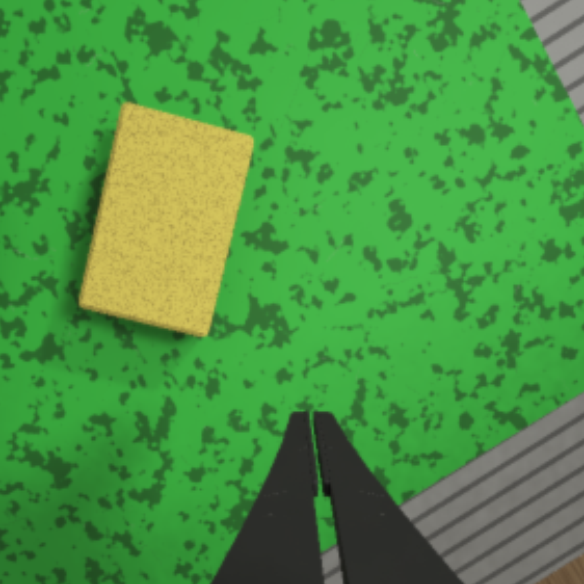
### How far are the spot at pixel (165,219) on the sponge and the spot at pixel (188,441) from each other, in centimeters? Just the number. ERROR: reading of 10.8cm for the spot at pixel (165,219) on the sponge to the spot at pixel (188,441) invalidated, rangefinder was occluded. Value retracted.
11.4

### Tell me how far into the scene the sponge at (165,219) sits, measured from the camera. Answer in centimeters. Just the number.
25

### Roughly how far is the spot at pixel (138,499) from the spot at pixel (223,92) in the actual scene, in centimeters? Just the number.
20.7

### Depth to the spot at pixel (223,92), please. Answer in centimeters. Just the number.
29.4

